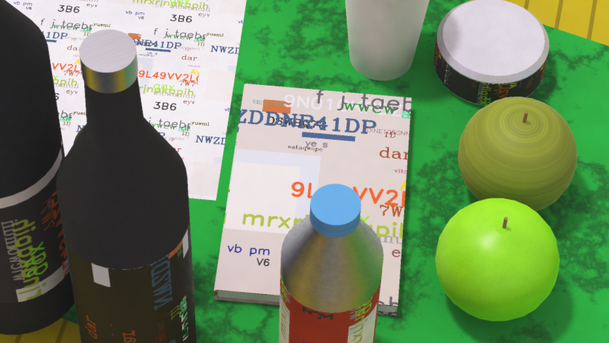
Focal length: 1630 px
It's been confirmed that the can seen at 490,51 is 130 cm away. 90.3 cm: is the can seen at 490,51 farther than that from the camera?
Yep.
